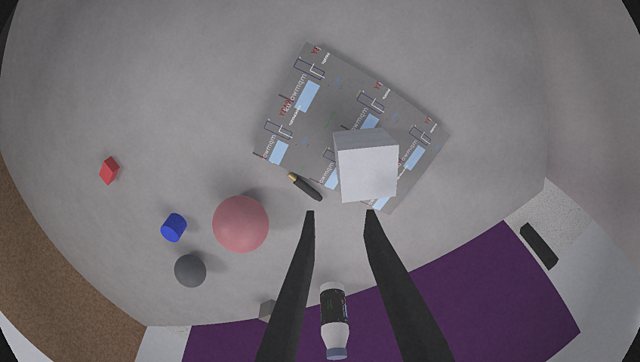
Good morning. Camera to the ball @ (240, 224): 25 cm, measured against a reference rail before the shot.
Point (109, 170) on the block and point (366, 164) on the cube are 42 cm apart.
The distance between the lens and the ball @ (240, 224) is 25 cm.
